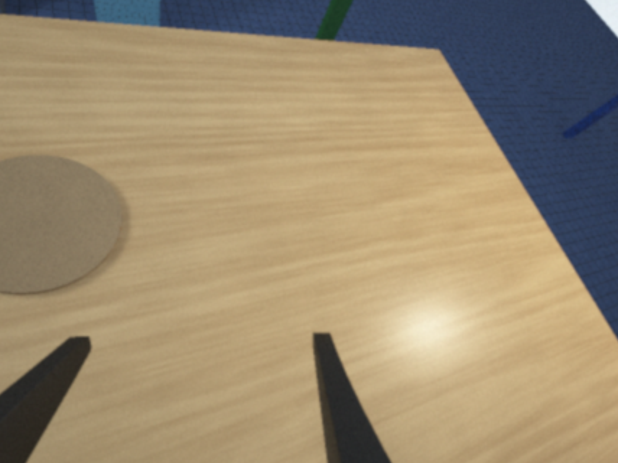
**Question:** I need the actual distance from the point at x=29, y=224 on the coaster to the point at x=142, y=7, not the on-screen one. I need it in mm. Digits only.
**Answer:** 1505

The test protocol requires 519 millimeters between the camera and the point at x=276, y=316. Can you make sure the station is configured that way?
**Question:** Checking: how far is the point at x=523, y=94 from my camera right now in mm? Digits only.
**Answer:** 2456

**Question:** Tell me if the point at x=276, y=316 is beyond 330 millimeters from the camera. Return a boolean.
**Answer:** false

